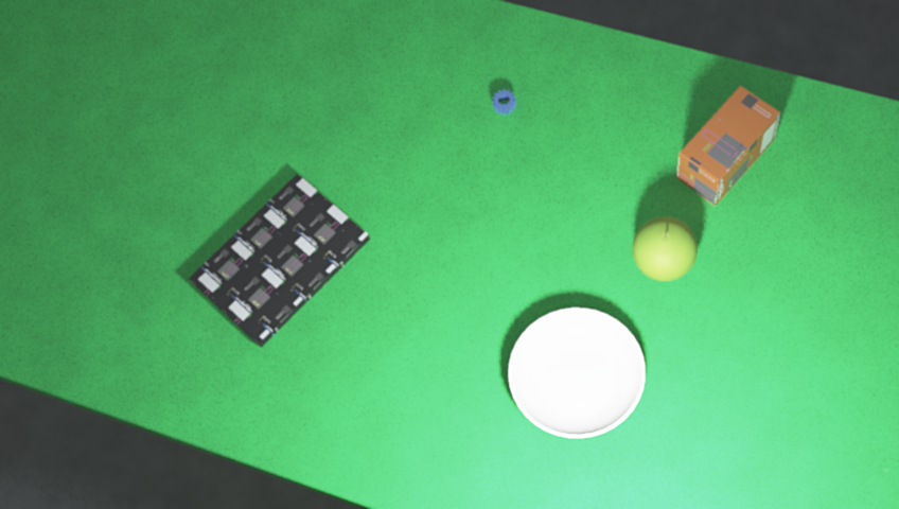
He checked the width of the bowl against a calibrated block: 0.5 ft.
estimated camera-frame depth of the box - 5.2 ft
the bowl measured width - 0.5 ft
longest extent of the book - 0.6 ft
